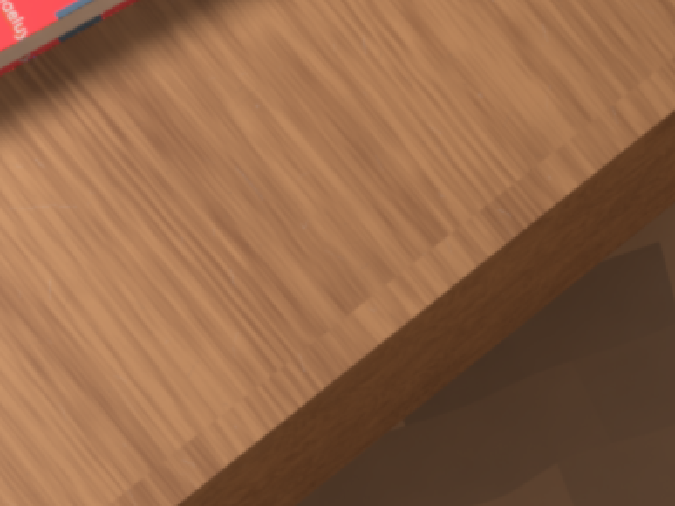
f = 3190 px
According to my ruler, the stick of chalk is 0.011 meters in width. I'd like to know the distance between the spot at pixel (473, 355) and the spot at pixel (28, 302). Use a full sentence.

The vector from the spot at pixel (473, 355) to the spot at pixel (28, 302) has a length of 0.291 meters.

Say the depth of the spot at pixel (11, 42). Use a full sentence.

The camera depth at the spot at pixel (11, 42) is 0.812 meters.

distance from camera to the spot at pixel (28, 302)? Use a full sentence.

The camera is separated from the spot at pixel (28, 302) by 0.822 meters.

